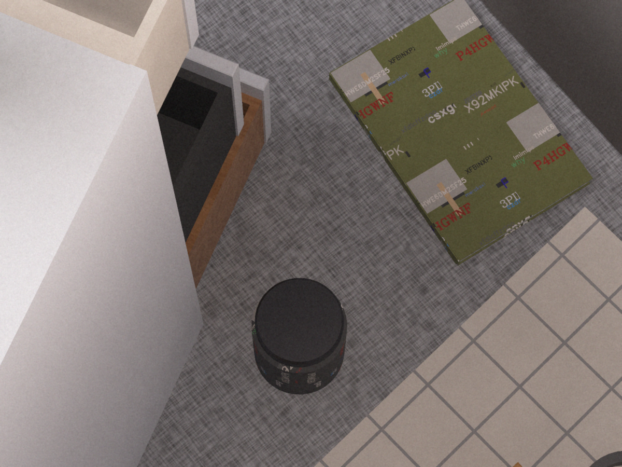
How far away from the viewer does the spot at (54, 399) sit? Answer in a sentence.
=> The camera is 1.074 metres from the spot at (54, 399).
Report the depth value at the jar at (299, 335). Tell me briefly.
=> Somewhere near 1.416 metres.
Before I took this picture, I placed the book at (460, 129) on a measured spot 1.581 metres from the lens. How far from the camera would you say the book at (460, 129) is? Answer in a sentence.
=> The depth is 1.581 metres.
